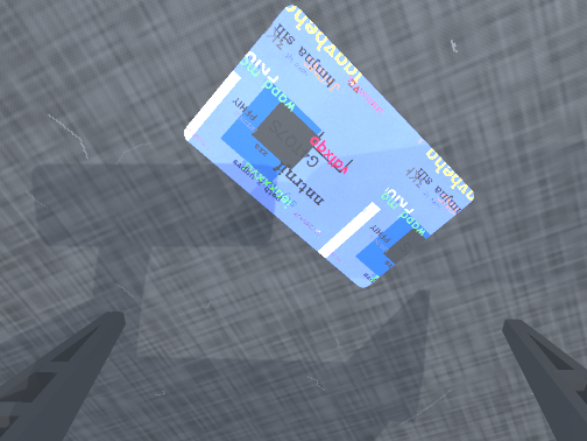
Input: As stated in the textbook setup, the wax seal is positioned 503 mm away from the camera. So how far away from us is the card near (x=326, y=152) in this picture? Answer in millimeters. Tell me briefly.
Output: 131 millimeters from the camera.
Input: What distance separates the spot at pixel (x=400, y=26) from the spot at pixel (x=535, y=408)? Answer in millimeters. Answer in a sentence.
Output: I get 170 millimeters.
